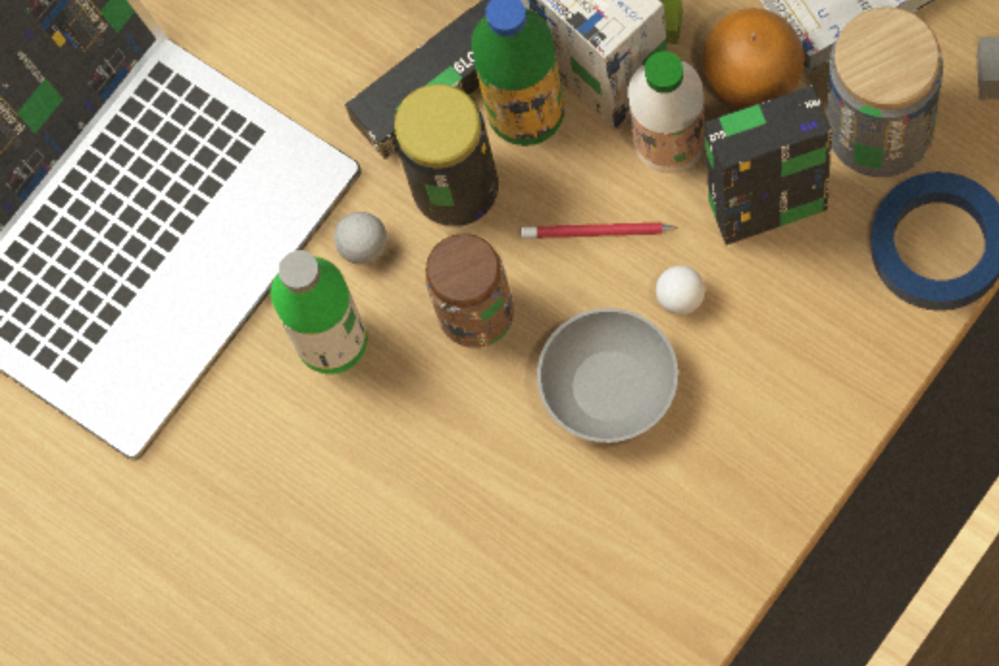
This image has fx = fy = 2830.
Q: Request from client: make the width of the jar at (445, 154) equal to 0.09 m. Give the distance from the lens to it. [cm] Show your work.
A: True size ≈ 6.7 cm
Endpoints: (405, 168), (488, 142)
Size in pixels = √((488 − 405)² + (168 − 142)²) = 87 px
Distance = focal length × true size ÷ size in pixels = 2830 × 6.7 ÷ 87 = 217.9 cm
